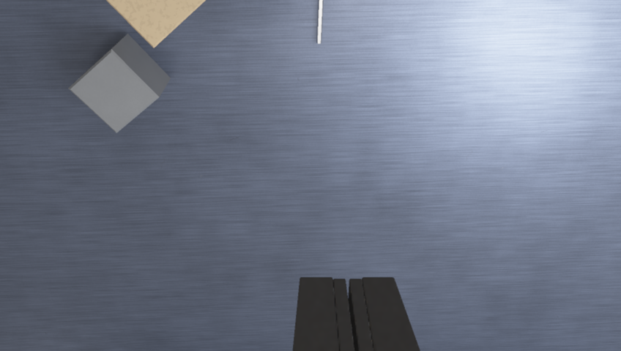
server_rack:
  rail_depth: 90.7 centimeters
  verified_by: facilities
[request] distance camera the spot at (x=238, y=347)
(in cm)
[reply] 42.3 centimeters
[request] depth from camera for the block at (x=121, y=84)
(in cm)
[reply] 28.2 centimeters
